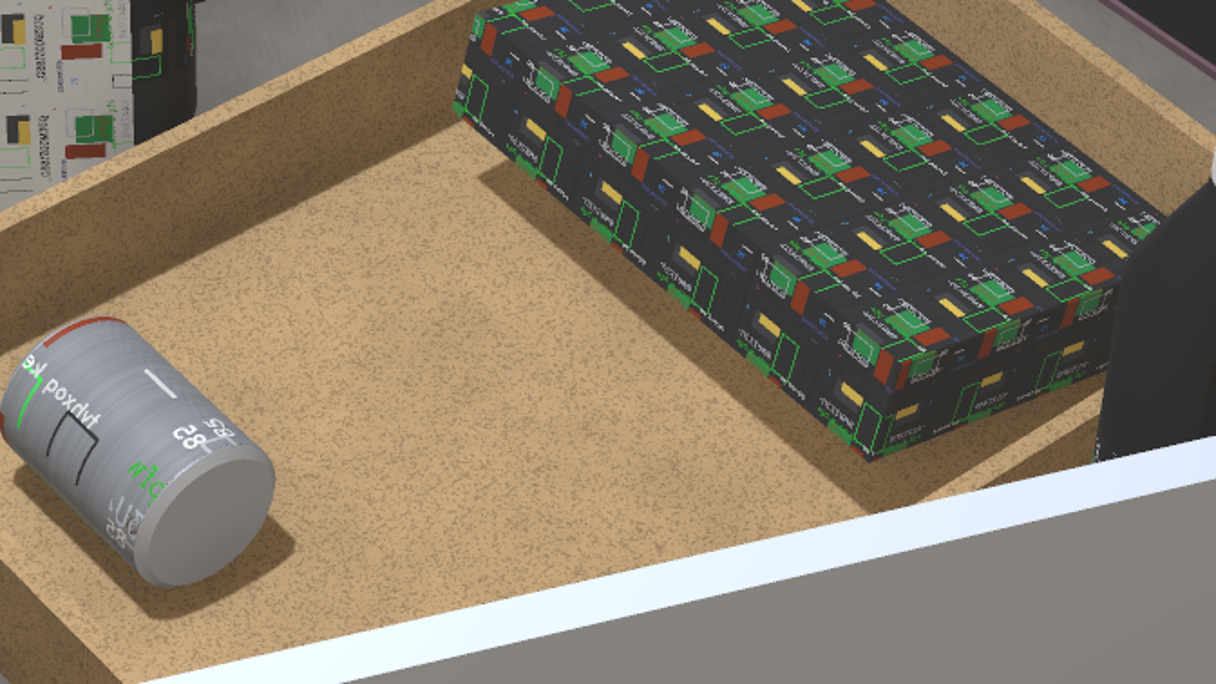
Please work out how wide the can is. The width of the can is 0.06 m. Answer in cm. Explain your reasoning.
Physical span ≈ 6.0 cm (as stated)
So the width is 6.0 cm.
